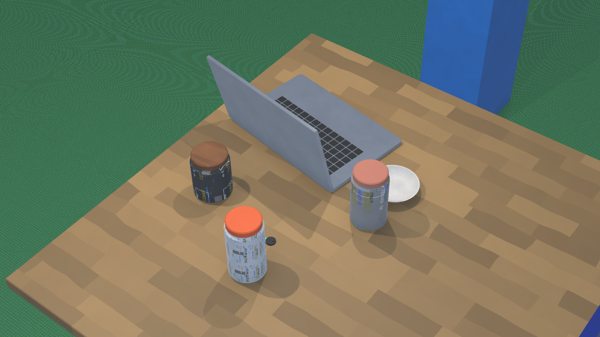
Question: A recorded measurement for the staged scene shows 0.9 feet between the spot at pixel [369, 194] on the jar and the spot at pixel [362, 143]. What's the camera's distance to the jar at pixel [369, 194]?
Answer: 5.8 feet

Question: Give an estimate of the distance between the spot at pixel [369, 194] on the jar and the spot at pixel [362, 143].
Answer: 0.9 feet

